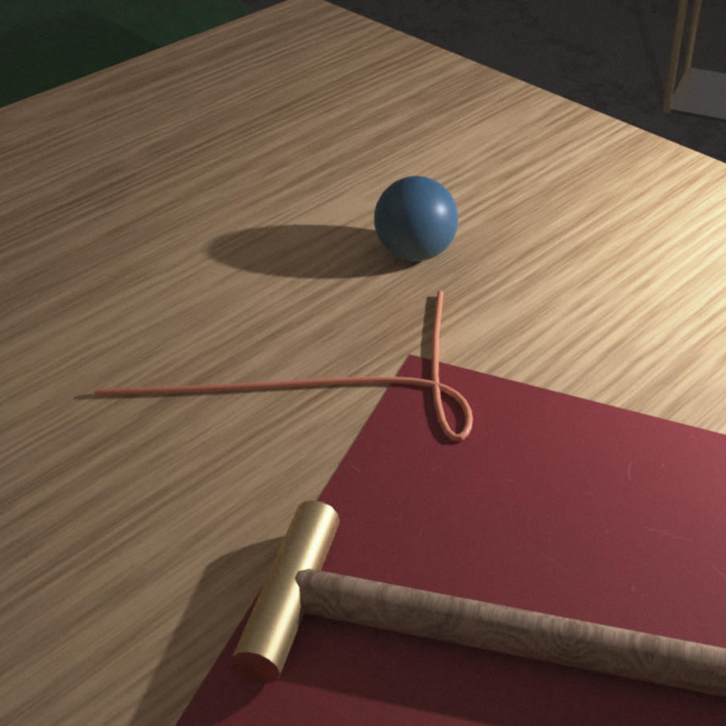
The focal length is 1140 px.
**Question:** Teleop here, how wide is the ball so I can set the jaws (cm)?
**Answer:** 6.4 cm

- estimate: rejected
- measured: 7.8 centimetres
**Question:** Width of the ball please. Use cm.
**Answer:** 7.8 cm

